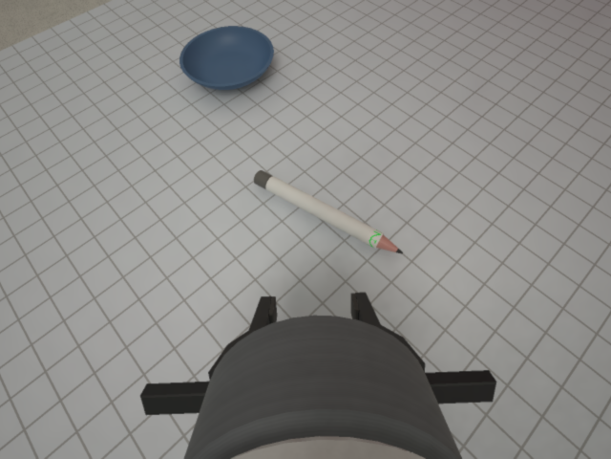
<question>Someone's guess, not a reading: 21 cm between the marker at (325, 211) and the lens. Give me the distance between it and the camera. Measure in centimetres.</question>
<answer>23 cm.</answer>
